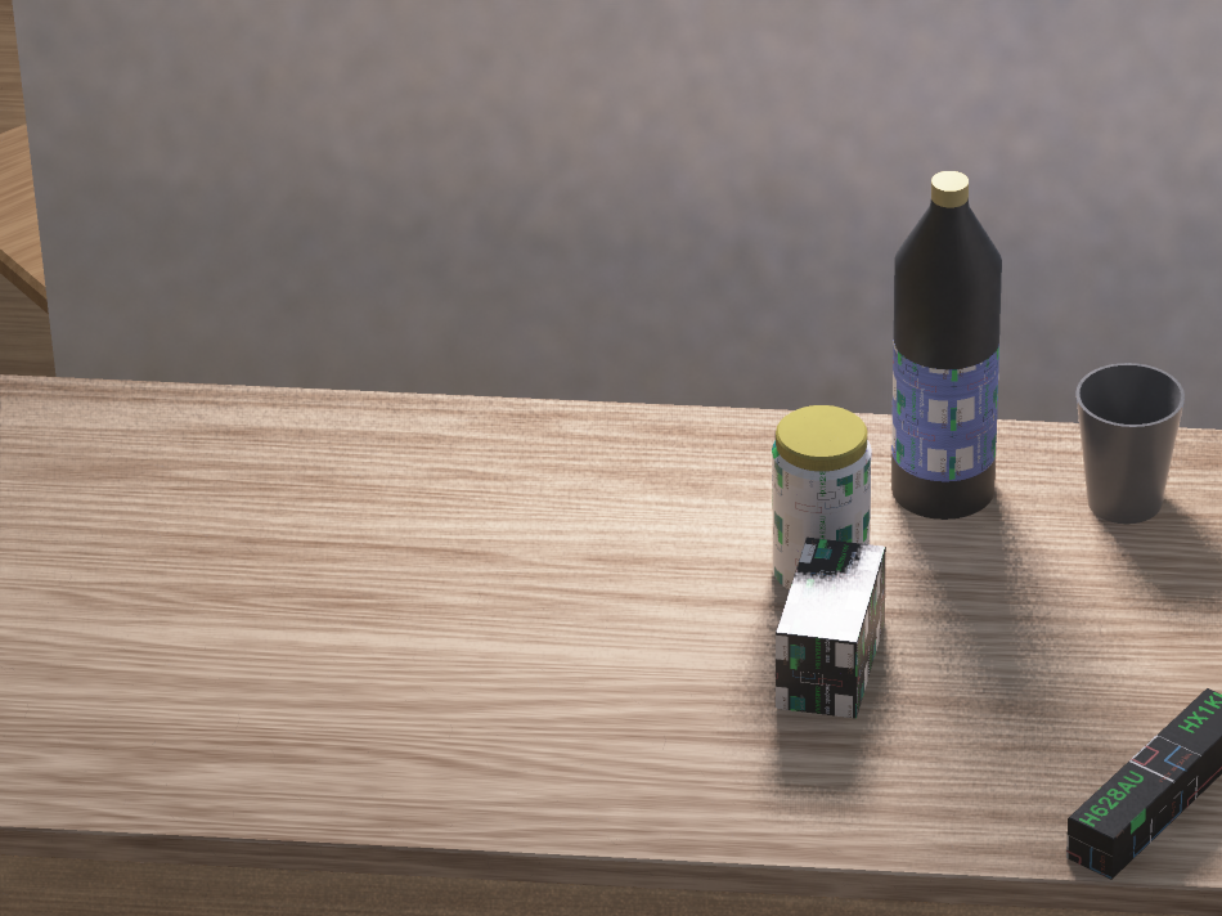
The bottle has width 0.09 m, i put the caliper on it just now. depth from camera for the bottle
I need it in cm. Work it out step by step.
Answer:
Physical size = 9.0 cm (given)
Endpoints: (893, 344), (998, 346)
Size in the image = √((998 − 893)² + (346 − 344)²) = 105 px
Focal length ≈ 4700 px
Depth = focal length × physical size / size in the image = 4700 × 9.0 / 105 = 402.9 cm
